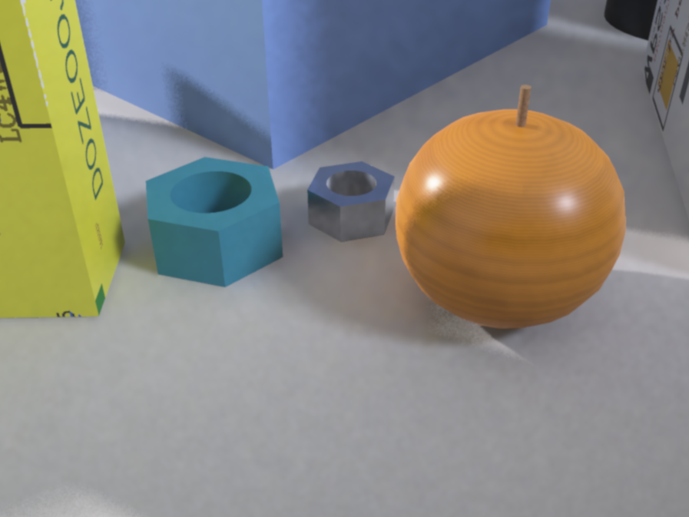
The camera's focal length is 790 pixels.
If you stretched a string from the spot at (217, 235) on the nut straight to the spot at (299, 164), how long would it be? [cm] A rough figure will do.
roughly 8cm
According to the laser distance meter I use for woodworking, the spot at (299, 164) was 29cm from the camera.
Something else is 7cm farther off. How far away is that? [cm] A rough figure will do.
36cm
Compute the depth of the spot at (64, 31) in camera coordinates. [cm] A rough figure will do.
roughly 20cm
